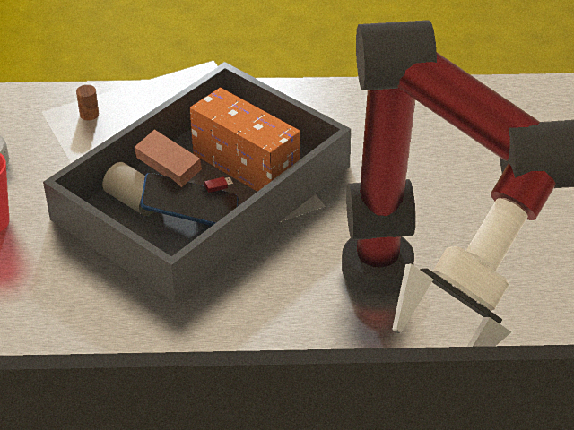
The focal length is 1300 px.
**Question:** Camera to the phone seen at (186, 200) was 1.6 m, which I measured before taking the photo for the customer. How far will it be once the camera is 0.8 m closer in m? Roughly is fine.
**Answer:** Going by the figure you gave, it's 0.8 m.

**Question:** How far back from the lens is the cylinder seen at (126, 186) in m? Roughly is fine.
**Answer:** The depth is 1.6 m.

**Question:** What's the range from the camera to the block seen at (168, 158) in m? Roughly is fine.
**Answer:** 1.6 m.

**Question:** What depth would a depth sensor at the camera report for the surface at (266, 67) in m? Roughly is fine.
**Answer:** That's 2.8 m.

